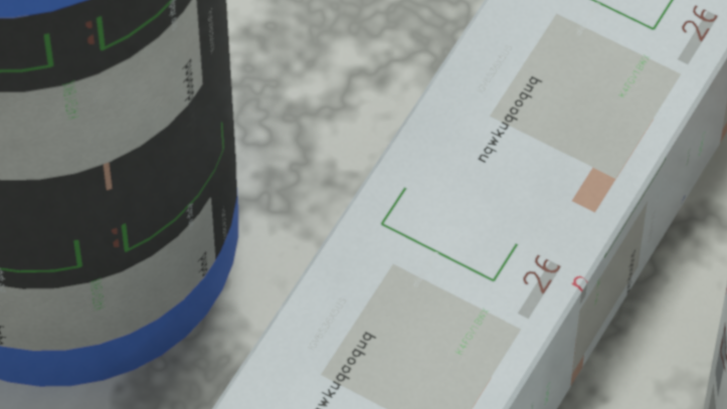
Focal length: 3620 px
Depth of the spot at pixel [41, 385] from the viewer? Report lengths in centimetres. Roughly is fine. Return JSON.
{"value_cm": 67}
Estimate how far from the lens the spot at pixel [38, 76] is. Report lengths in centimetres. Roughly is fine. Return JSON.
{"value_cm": 57}
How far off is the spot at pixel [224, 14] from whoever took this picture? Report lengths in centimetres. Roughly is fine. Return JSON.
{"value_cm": 61}
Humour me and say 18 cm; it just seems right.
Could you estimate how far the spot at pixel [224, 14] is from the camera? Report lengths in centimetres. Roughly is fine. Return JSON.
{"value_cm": 61}
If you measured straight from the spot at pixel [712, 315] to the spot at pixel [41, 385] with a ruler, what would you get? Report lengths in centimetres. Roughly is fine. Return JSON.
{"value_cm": 13}
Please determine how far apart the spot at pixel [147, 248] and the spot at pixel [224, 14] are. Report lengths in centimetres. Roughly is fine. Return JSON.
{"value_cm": 5}
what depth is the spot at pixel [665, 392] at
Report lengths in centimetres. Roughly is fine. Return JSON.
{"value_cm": 67}
